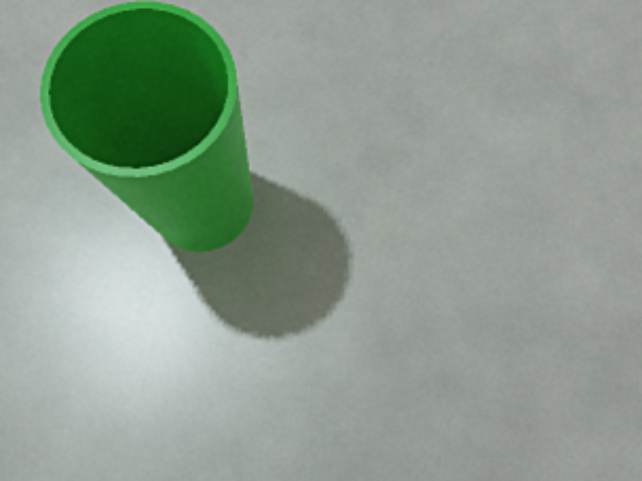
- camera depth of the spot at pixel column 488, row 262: 38.9 centimetres
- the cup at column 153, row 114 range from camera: 37.7 centimetres
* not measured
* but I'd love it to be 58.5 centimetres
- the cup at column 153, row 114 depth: 37.7 centimetres
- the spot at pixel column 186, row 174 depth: 31.1 centimetres
